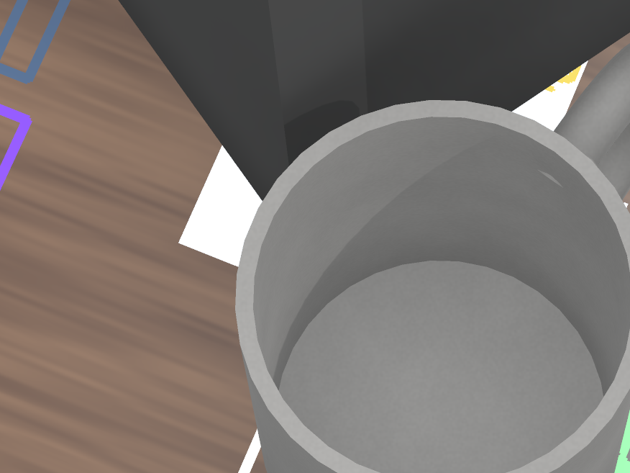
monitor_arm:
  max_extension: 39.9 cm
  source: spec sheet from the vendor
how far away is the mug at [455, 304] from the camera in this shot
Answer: 67.9 cm
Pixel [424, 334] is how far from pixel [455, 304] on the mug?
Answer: 0.8 cm
